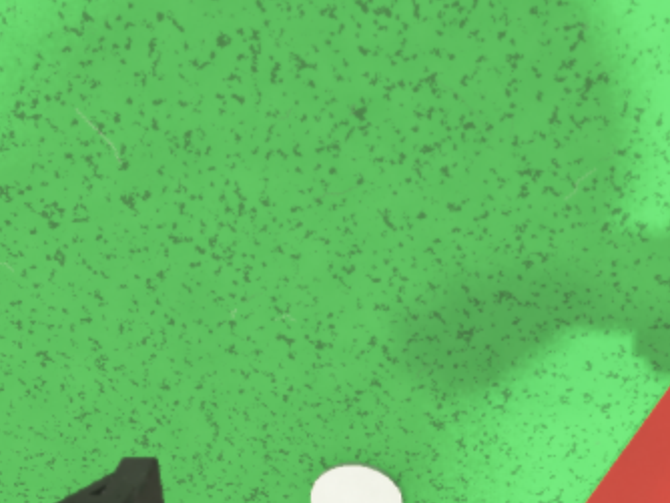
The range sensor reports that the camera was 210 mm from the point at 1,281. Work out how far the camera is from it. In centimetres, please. 21 cm
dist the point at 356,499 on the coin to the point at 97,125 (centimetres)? 10.7 cm
